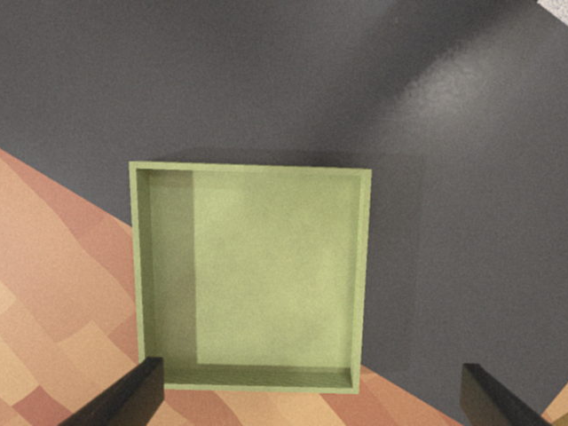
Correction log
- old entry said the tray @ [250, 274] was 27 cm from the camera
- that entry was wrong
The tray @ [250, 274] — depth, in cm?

23.2

